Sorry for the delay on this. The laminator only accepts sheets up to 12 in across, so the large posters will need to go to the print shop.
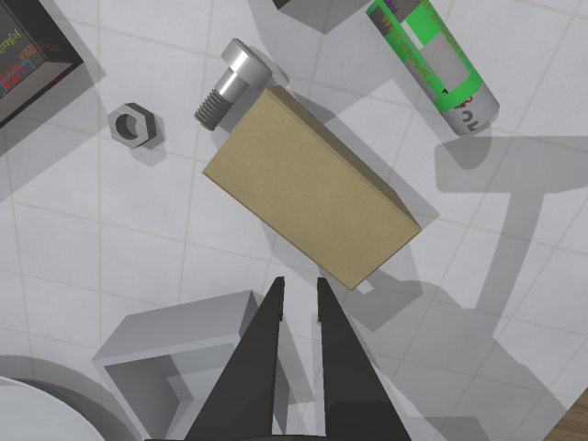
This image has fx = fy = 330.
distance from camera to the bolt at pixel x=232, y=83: 5.8 in.
